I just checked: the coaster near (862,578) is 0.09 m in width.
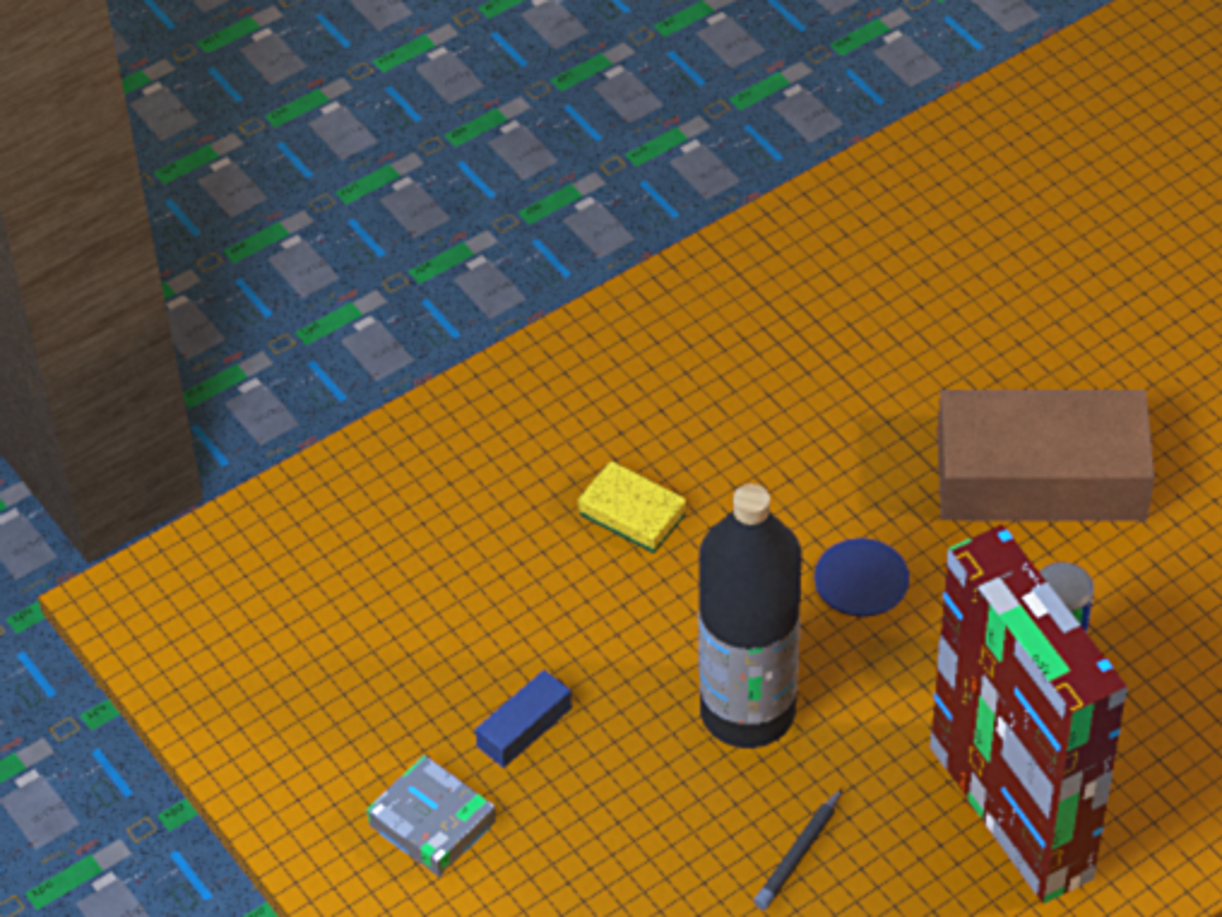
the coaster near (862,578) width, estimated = 0.09 m
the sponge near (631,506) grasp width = 0.06 m
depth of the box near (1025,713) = 2.97 m
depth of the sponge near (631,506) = 3.36 m
